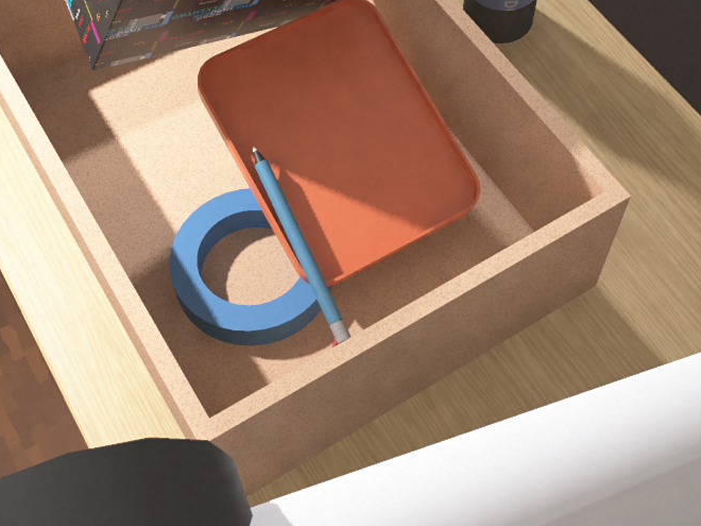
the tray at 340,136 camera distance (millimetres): 740
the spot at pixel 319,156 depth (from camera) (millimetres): 734
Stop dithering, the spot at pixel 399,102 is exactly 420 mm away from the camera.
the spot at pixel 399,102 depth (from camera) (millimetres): 420
